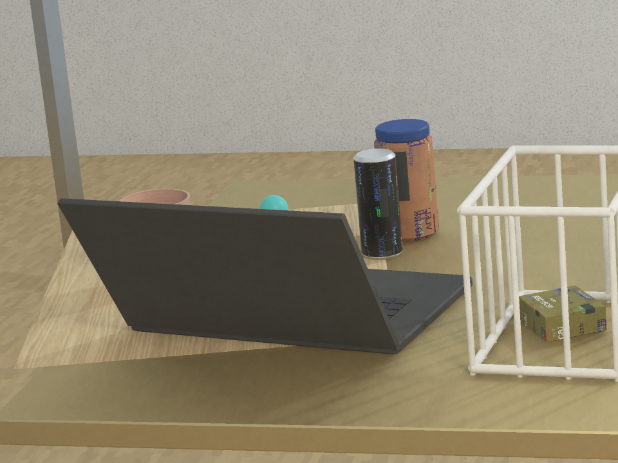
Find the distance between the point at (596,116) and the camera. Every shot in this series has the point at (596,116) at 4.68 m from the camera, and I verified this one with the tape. 4.68 m
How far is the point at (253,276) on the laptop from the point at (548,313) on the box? 0.28 m
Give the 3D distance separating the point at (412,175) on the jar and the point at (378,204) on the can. 0.07 m
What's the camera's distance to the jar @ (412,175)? 2.06 m
